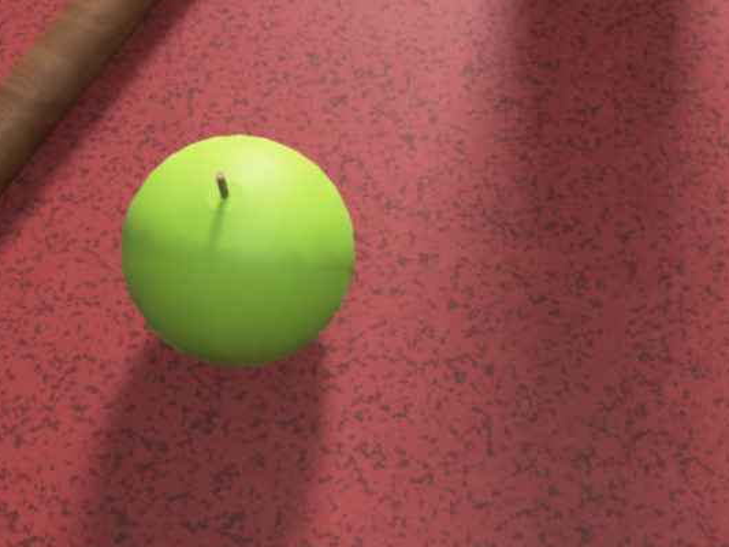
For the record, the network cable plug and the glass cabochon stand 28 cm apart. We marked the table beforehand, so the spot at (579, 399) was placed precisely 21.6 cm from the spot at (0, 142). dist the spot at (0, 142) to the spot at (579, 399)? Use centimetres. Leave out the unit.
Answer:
21.6
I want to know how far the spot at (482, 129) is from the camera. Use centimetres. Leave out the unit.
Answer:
33.6
